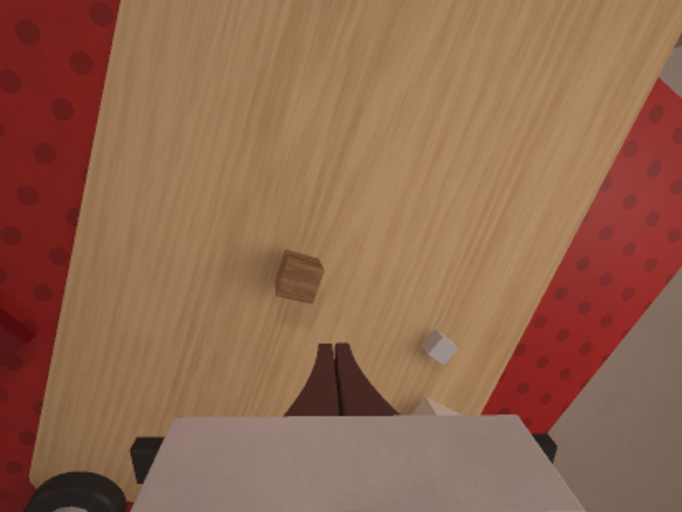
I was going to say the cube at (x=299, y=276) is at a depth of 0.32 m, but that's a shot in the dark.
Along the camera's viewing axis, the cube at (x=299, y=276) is 0.295 m out.
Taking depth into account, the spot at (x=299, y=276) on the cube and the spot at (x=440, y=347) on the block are 0.167 m apart.
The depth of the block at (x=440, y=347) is 0.367 m.
